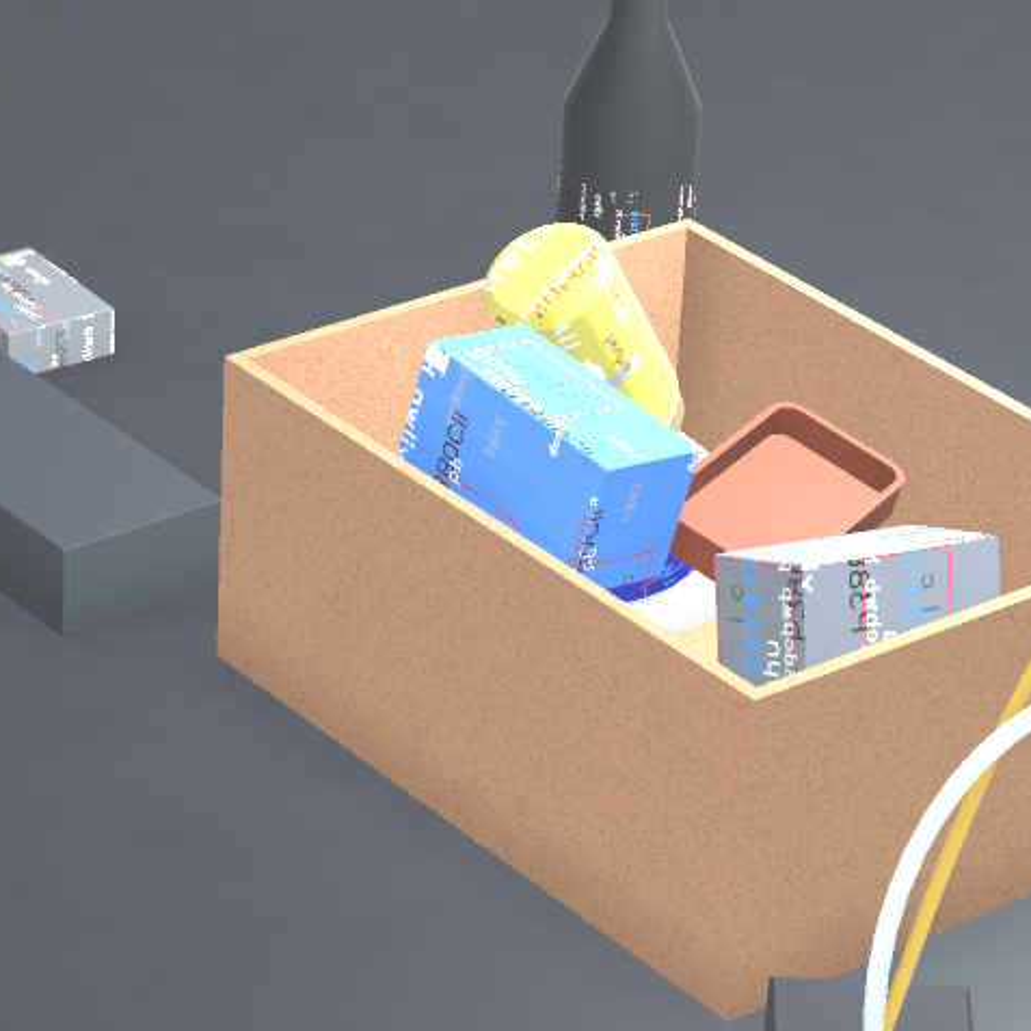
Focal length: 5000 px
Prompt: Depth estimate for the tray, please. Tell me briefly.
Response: Depth: 2.47 m.

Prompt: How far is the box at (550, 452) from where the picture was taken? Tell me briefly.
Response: About 2.36 m from the camera.

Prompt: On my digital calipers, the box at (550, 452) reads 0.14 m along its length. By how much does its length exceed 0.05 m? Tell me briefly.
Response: That comes to 0.09 m.

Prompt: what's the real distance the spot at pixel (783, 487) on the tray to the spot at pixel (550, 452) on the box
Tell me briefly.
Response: 0.16 m

